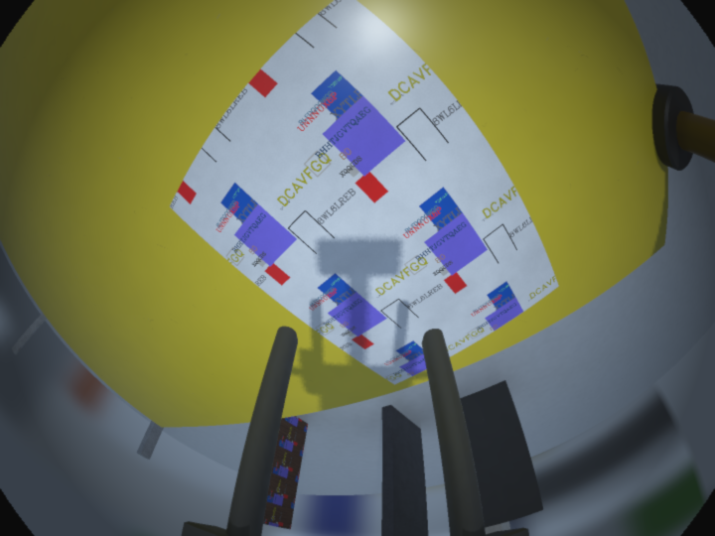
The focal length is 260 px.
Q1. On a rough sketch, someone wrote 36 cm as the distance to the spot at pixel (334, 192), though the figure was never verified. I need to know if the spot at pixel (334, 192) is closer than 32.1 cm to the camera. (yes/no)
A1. Yes

